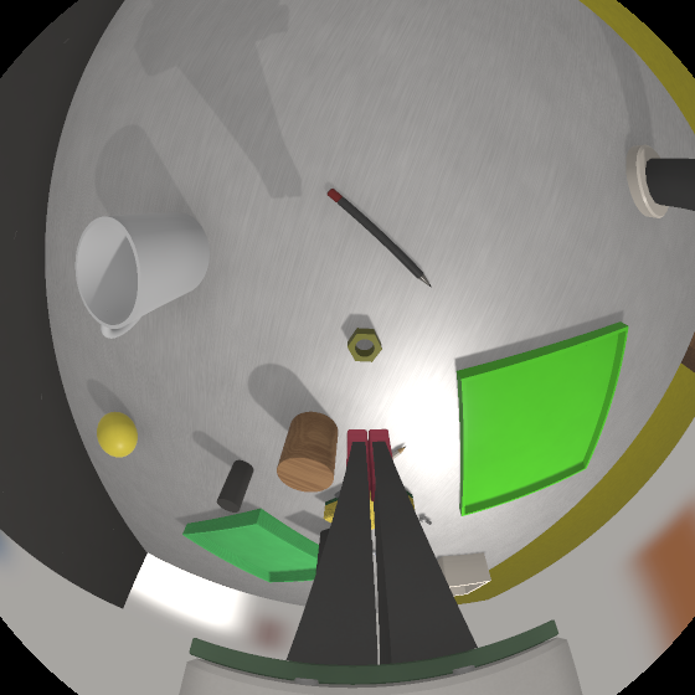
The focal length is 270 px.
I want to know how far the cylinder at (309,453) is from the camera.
224 mm from the camera.
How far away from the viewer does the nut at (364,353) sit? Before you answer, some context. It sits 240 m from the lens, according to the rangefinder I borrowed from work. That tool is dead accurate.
I think there's been a mix-up: it looks like 240 mm, not 240 m.
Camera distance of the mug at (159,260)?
About 145 mm.
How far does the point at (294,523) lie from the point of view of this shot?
384 mm, roughly.
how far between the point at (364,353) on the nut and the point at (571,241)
Around 235 mm.
